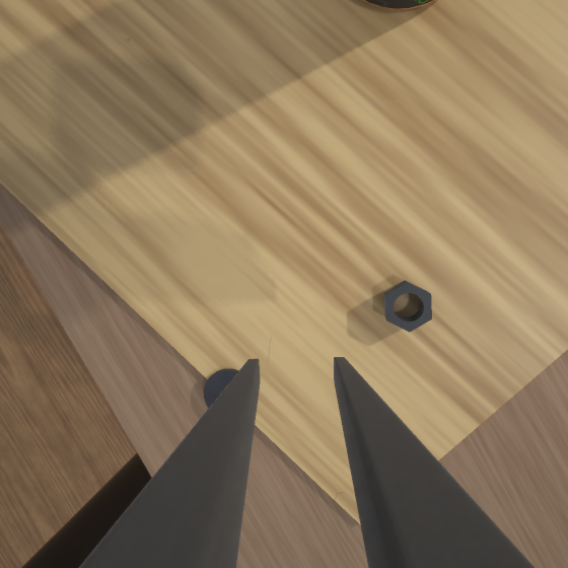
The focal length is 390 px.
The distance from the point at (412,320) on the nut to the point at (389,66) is 93 millimetres.
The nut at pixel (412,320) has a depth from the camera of 145 millimetres.
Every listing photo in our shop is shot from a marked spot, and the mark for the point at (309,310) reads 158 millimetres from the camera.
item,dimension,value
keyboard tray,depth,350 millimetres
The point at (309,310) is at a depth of 158 millimetres.
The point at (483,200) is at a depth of 142 millimetres.
